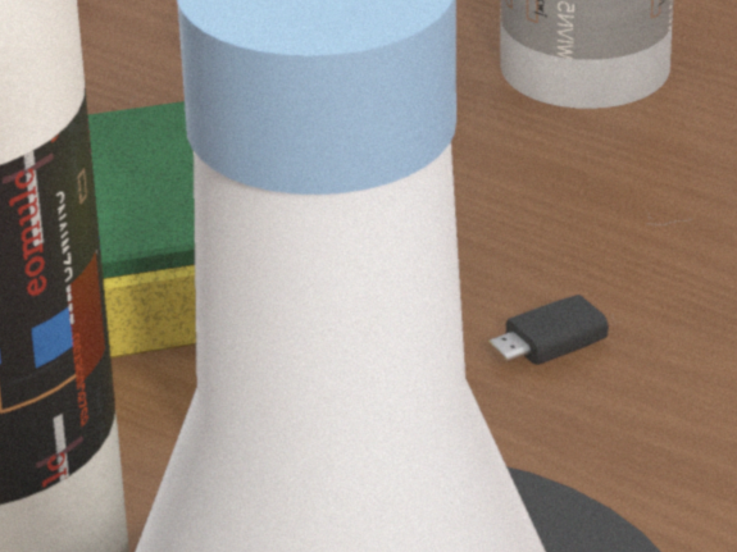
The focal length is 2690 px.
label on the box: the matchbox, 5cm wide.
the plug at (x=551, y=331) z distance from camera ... 62cm
